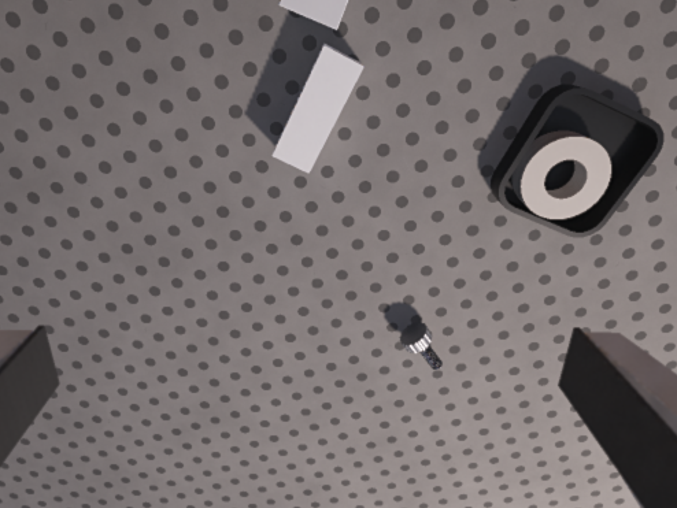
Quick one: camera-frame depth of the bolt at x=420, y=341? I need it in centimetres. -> About 42.3cm
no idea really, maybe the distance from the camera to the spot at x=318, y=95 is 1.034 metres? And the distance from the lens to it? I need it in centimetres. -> About 31.7cm
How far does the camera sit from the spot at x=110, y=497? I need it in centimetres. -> About 56cm
